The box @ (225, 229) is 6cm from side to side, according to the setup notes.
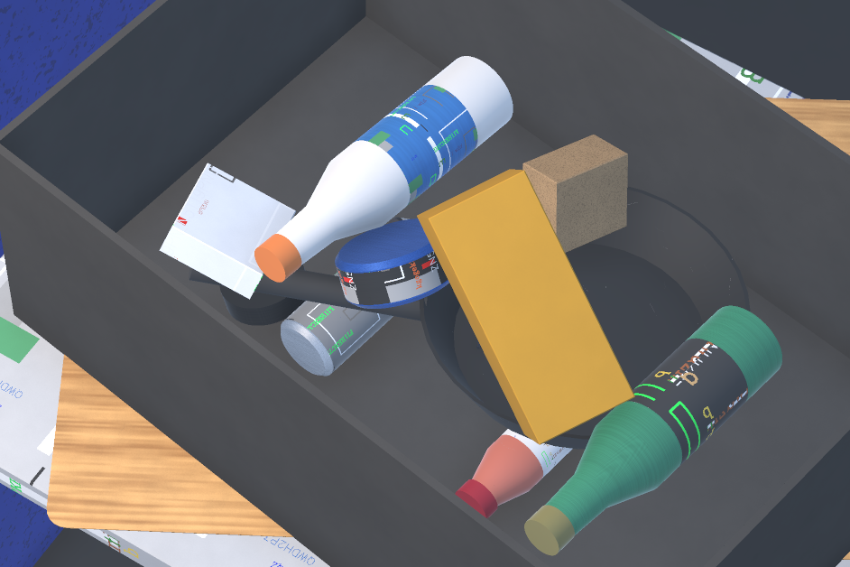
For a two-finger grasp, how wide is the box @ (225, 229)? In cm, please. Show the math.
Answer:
True size: about 6.0 cm, as given
Answer: 6.0 cm
